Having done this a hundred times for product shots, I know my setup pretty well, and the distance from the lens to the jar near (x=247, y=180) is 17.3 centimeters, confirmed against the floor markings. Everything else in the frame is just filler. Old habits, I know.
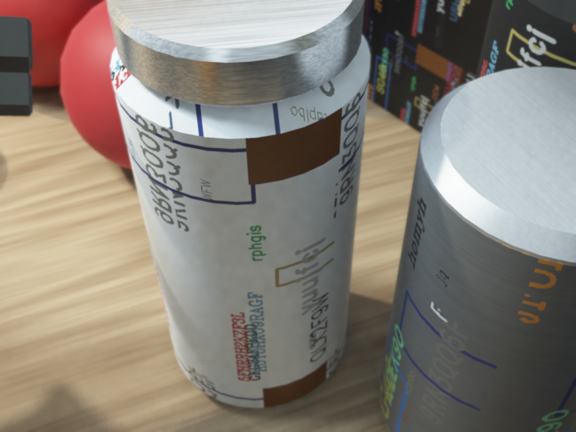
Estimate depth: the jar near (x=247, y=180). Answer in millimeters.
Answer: 173 millimetres
